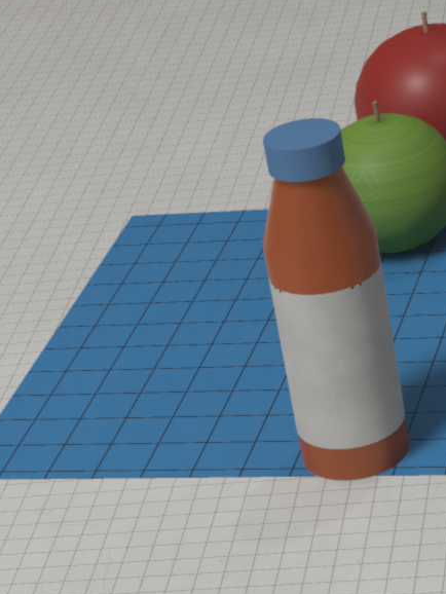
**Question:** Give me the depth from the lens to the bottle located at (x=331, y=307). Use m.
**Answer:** 0.833 m

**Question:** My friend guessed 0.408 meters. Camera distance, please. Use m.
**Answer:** 0.833 m

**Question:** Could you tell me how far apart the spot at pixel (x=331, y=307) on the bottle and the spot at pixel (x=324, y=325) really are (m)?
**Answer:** 0.008 m

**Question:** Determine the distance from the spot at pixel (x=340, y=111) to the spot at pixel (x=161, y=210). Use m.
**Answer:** 0.14 m

